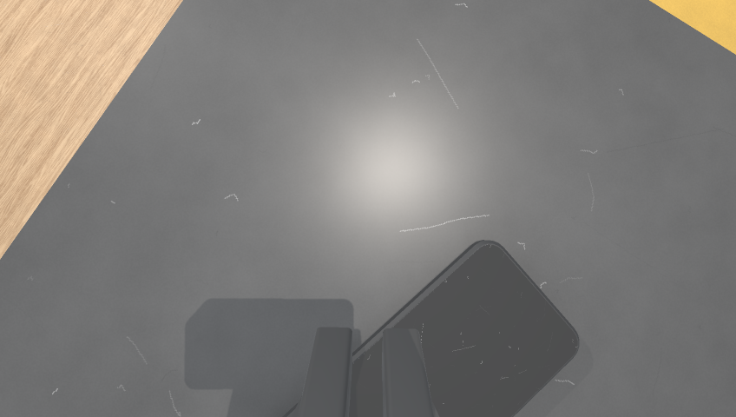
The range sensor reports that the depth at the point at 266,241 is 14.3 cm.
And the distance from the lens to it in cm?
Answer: 14.3
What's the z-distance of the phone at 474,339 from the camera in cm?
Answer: 13.8
